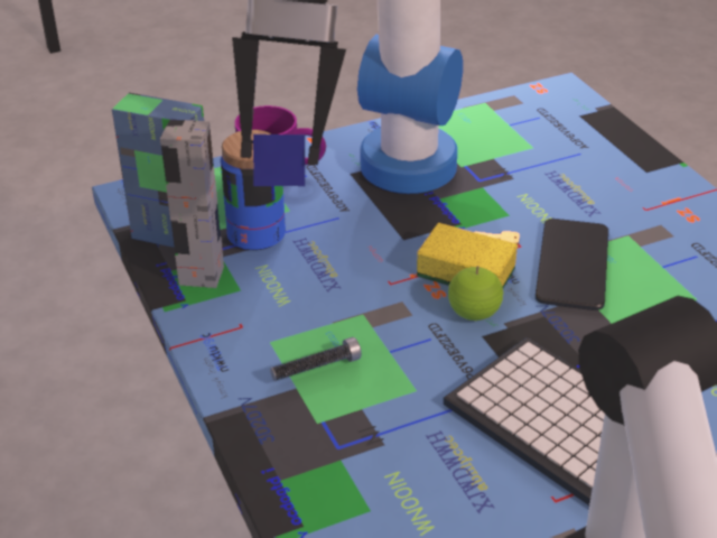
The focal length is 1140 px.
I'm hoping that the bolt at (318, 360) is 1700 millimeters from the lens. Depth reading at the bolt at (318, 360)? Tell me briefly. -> Roughly 1177 millimeters.
